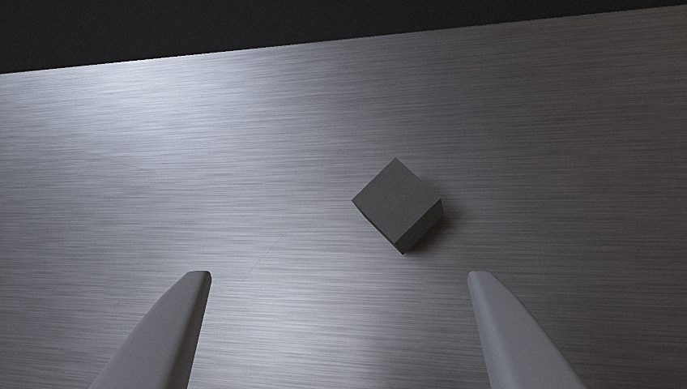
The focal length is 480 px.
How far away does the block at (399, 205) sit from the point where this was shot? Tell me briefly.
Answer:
The block at (399, 205) is at a depth of 22.7 cm.
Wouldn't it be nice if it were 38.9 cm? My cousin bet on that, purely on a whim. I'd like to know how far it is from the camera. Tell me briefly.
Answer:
The depth of the block at (399, 205) is 22.7 cm.
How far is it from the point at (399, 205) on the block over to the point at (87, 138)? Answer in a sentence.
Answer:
As the crow flies, the point at (399, 205) on the block to the point at (87, 138) is 22.9 cm.
